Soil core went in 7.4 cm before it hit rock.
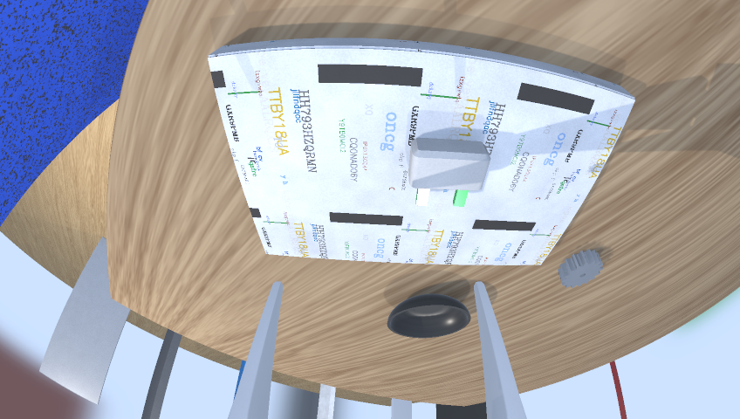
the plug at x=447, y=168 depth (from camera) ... 14.3 cm
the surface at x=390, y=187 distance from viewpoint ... 17.6 cm
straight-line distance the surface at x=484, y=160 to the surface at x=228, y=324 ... 43 cm
